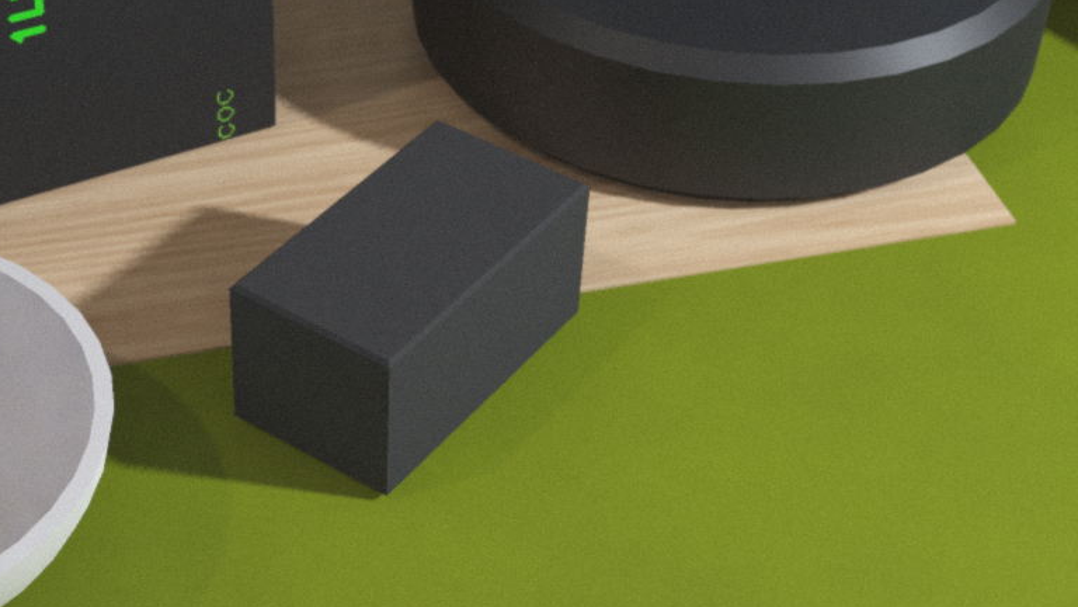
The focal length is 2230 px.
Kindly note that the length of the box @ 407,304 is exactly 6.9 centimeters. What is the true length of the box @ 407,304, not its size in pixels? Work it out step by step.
Physical size = 6.9 cm, as given
Answer: 6.9 cm
